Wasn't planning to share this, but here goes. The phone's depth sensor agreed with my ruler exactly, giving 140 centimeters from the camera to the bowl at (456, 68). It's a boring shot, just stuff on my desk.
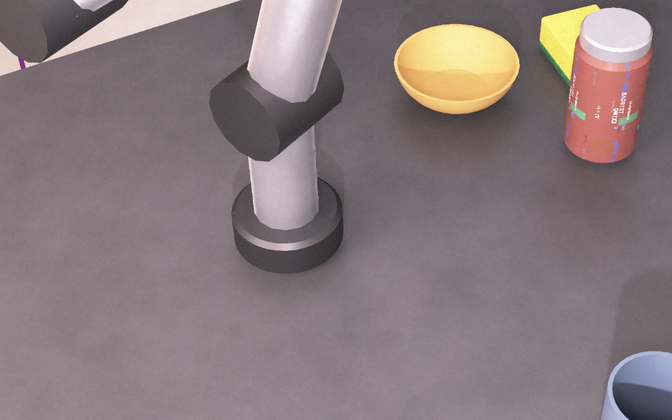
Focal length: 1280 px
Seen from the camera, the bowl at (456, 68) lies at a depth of 140 centimeters.
